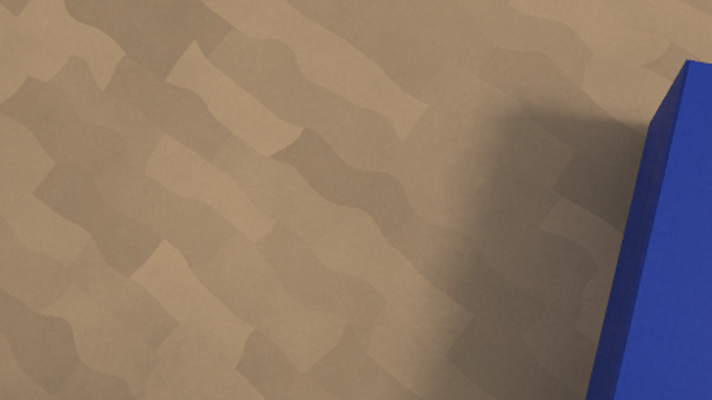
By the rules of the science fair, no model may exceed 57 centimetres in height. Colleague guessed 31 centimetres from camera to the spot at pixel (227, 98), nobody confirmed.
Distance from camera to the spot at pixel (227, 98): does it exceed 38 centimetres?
no
